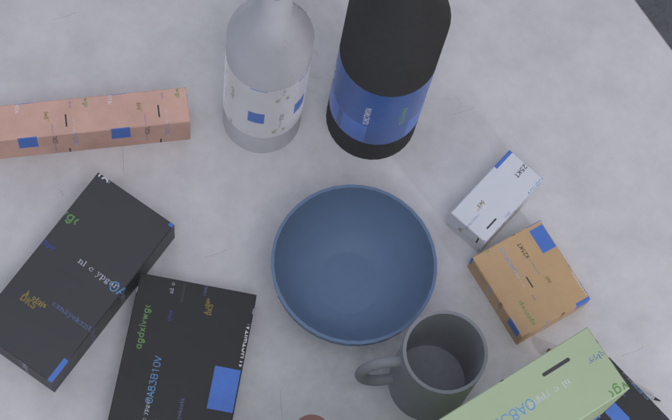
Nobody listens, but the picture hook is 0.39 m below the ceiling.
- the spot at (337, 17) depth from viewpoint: 1.67 m.
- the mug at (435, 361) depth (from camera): 1.56 m.
